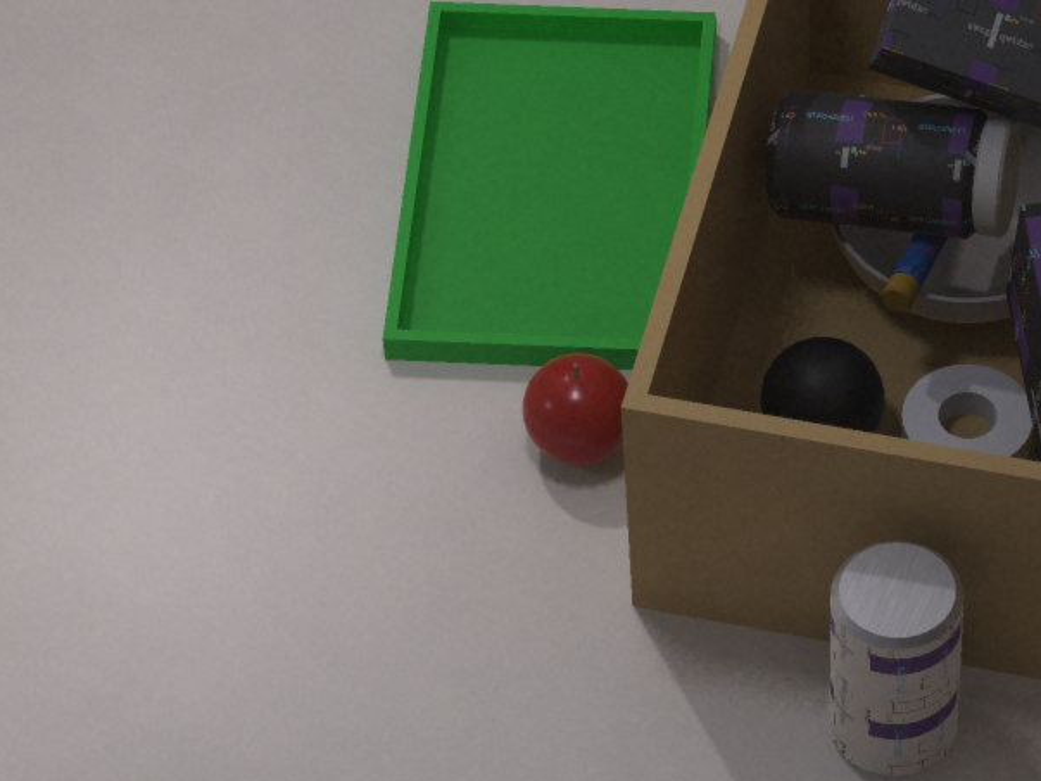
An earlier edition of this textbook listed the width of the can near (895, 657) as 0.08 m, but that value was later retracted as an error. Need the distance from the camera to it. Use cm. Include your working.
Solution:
Real size ≈ 6.4 cm
Edge pixels: (831, 658), (960, 658)
Size in the image = 960 - 831 = 129 px
Focal length ≈ 4330 px
Distance from the camera = focal length * real size / size in the image = 4330 * 6.4 / 129 = 214.8 cm
